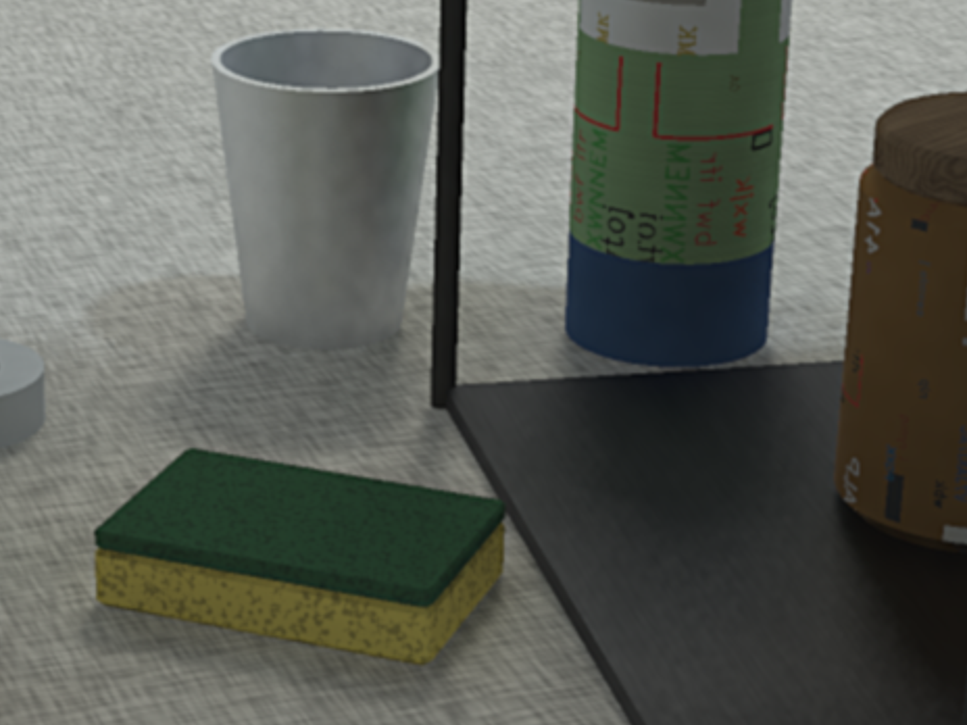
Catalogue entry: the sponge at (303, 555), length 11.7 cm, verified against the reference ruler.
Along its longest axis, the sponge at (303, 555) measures 11.7 cm.
